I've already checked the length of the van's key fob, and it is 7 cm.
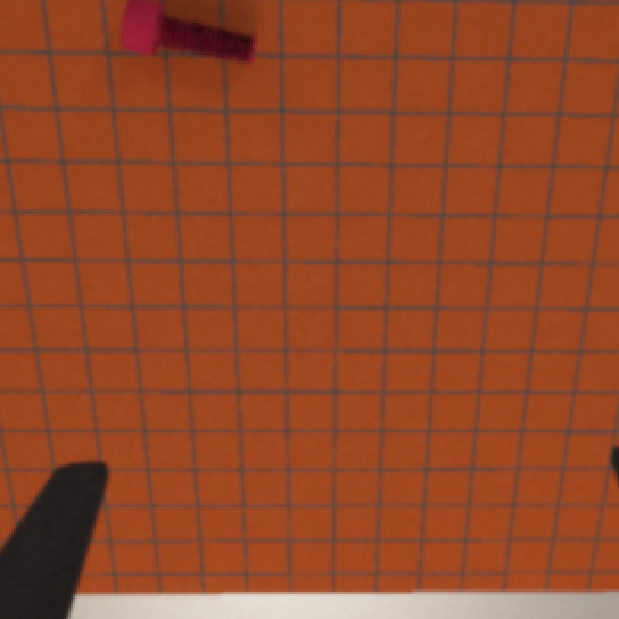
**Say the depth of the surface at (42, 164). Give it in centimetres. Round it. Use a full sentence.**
The camera depth at the surface at (42, 164) is 29 cm.

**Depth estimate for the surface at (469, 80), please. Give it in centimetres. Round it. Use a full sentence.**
The surface at (469, 80) sits 27 cm from the camera.

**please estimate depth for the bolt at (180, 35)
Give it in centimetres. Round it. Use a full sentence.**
The distance between the lens and the bolt at (180, 35) is 25 cm.

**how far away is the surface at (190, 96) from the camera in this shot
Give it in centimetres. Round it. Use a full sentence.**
The distance between the lens and the surface at (190, 96) is 27 cm.

